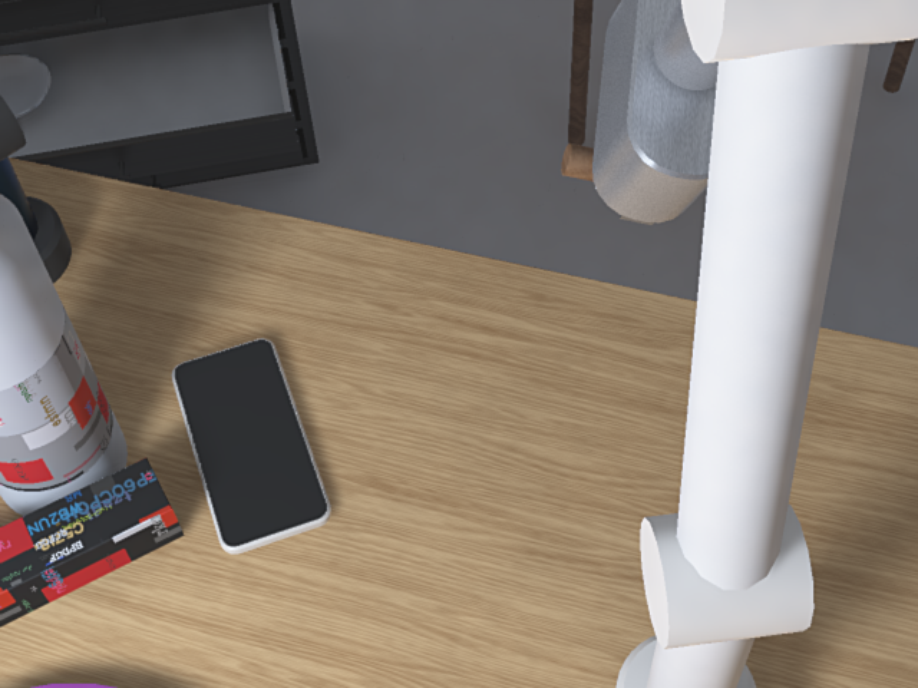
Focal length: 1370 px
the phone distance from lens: 910 mm
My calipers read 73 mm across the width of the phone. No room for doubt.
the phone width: 73 mm
